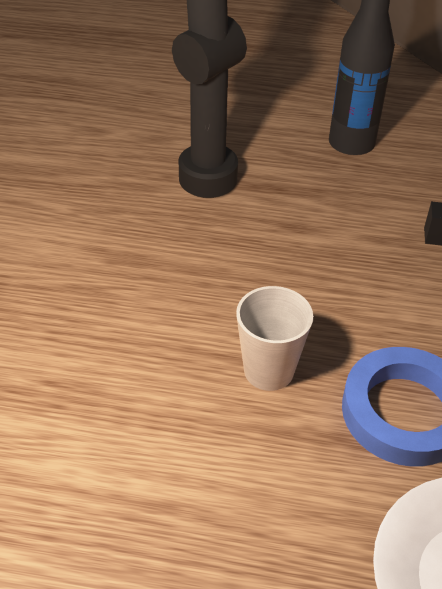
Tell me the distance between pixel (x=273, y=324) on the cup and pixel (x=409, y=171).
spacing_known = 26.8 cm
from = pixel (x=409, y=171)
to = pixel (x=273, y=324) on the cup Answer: 26.8 cm.
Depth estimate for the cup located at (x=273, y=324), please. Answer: 59 cm.
